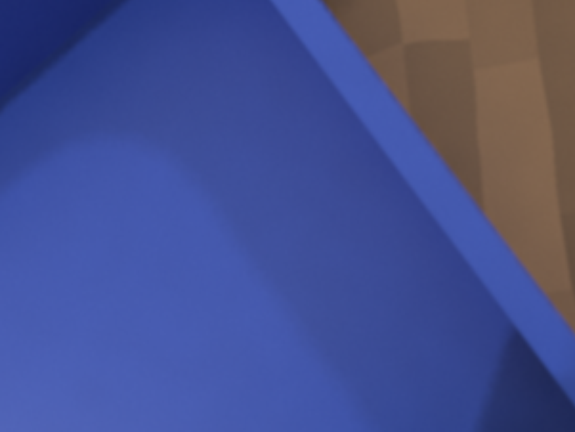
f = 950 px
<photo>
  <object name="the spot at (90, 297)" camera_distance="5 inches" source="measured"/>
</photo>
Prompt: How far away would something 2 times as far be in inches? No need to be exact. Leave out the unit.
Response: 10

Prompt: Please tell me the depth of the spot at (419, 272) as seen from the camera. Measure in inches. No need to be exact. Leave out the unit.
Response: 4

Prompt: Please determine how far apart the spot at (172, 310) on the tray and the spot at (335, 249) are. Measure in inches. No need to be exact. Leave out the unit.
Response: 1

